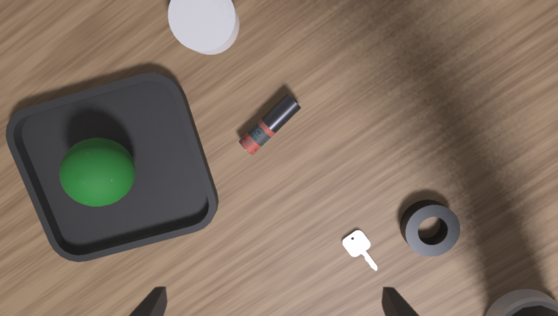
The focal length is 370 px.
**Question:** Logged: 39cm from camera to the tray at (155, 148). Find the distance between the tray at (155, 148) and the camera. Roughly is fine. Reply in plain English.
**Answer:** Depth: 39cm.

